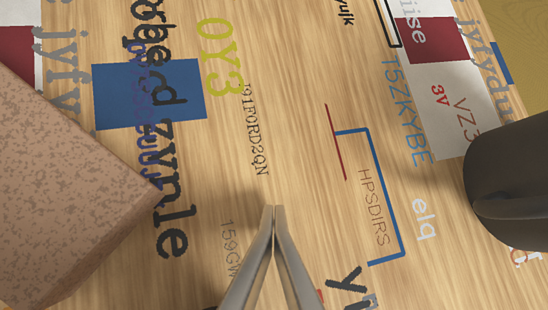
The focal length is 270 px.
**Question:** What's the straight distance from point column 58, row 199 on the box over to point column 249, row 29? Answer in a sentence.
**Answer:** They're about 14.7 centimetres apart.

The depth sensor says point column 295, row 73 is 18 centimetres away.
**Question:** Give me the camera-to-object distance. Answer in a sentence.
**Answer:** That's 18 centimetres.

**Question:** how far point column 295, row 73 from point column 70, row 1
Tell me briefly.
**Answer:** Straight line: 14.3 centimetres.

